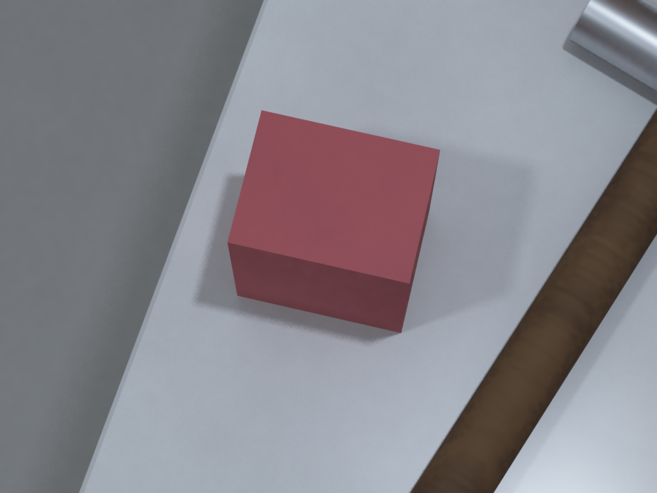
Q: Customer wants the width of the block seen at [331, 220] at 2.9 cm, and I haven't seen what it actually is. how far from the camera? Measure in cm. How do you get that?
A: Physical size ≈ 6.4 cm
Edges: (238, 199), (421, 241)
Apparent size = √((421 − 238)² + (241 − 199)²) = 188 px
Focal length ≈ 1900 px
Depth = focal length × physical size / apparent size = 1900 × 6.4 / 188 = 64.7 cm
